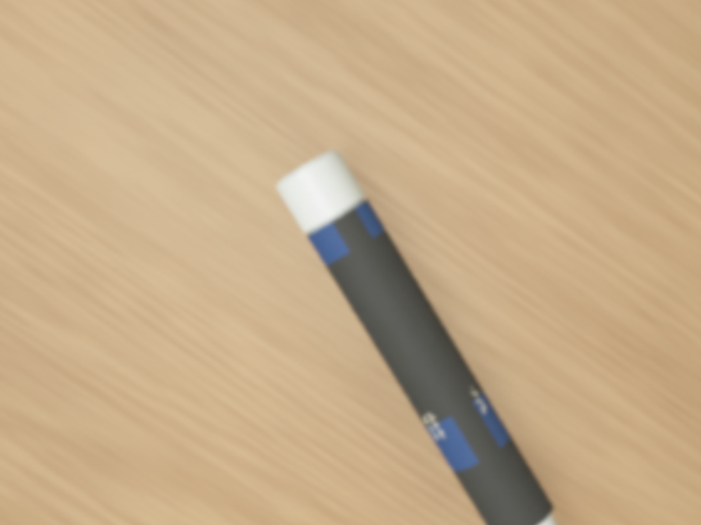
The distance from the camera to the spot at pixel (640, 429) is 29 cm.
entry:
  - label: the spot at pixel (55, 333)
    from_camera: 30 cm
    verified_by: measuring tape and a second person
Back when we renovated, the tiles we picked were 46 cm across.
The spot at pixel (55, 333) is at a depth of 30 cm.
